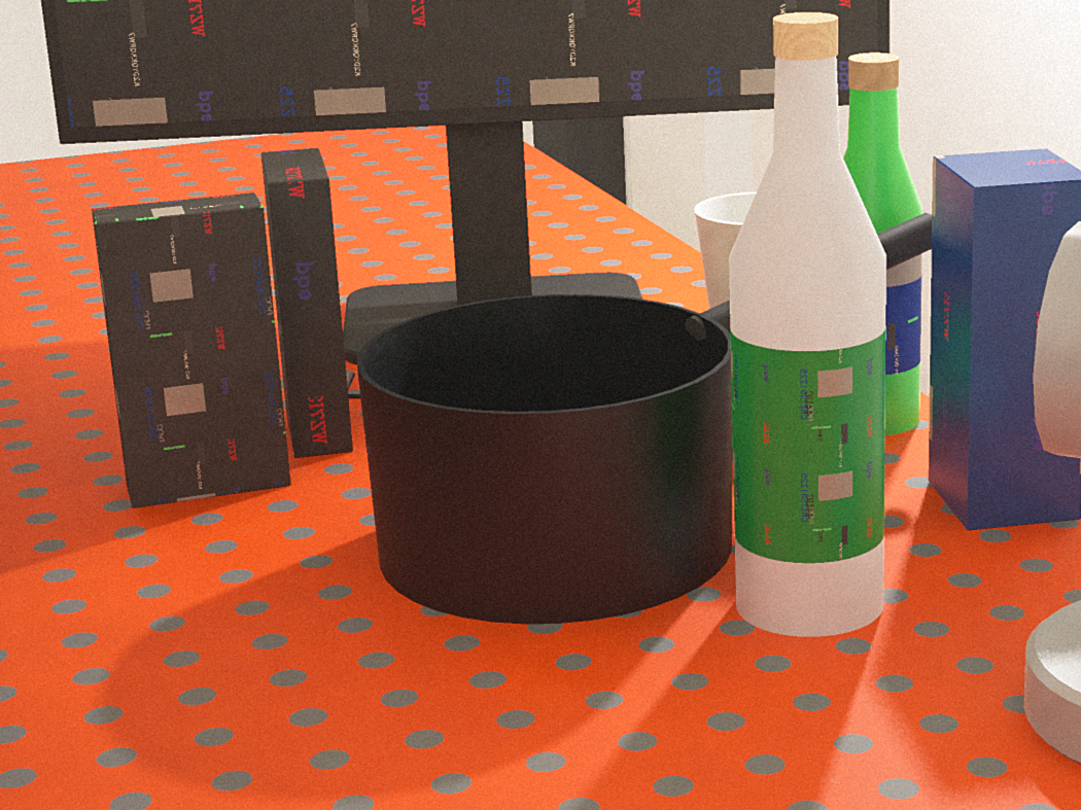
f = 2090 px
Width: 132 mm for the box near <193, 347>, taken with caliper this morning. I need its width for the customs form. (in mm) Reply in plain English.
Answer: According to the information above, 132 mm.
